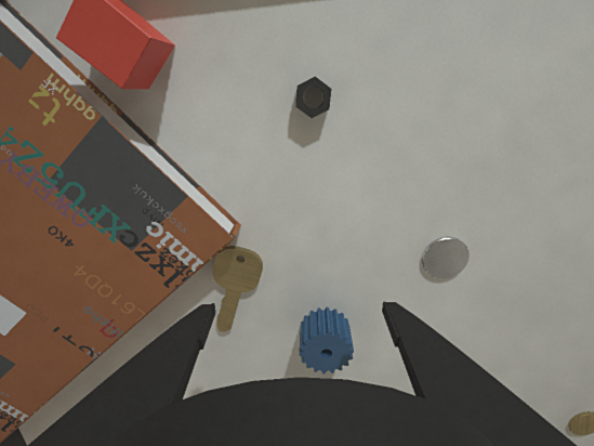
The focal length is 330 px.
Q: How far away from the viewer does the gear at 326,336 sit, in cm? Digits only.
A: 15.1
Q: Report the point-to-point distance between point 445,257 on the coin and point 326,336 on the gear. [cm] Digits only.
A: 6.6
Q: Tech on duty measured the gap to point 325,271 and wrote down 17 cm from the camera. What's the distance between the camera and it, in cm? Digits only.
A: 17
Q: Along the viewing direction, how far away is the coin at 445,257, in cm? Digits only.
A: 16.2
